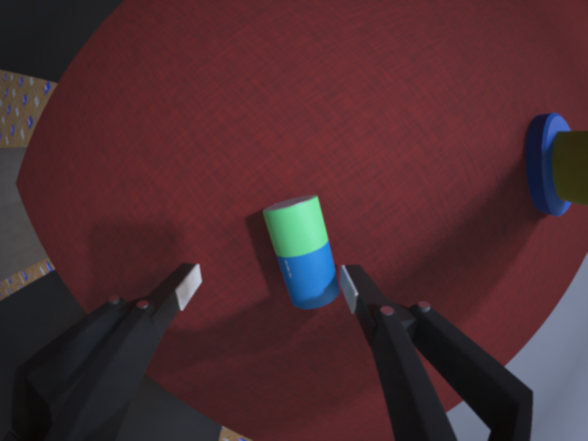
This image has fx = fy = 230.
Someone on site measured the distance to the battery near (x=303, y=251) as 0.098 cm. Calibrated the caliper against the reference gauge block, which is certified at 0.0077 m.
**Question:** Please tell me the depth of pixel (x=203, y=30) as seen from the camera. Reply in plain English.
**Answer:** 0.096 m.

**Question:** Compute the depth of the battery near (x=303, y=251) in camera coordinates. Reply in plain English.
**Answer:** Roughly 0.098 m. The 0.098 cm figure must have the wrong number or unit.

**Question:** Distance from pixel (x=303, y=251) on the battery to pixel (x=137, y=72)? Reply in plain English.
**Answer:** That's roughly 0.146 m.

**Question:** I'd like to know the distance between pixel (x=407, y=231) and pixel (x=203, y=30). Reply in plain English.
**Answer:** They're about 0.17 m apart.

